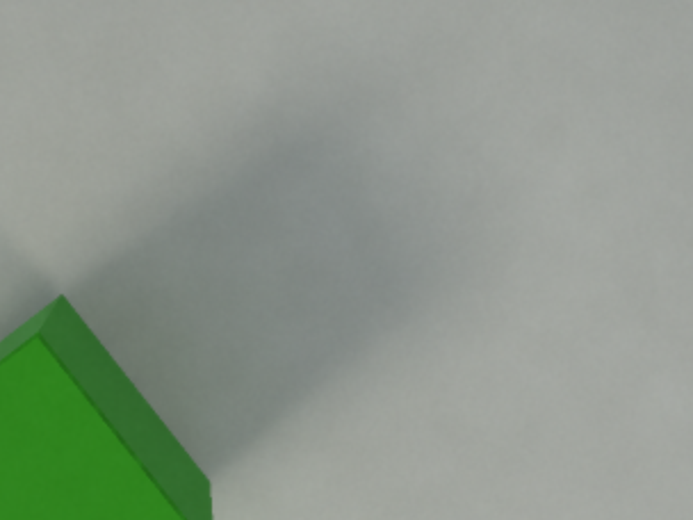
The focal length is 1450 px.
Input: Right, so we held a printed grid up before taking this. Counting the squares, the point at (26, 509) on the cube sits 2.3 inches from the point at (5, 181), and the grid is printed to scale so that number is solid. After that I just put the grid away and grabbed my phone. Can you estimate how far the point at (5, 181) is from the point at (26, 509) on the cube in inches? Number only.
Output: 2.3
